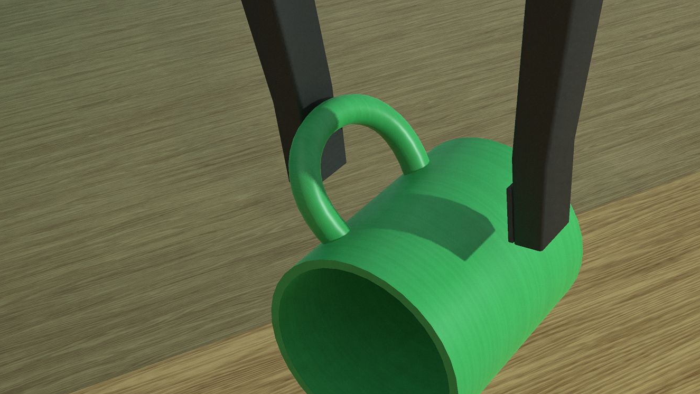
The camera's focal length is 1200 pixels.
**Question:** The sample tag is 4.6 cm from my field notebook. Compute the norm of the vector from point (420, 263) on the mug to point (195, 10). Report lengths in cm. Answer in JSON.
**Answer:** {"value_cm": 322.1}

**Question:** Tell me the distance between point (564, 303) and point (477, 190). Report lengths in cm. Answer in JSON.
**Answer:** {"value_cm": 47.8}

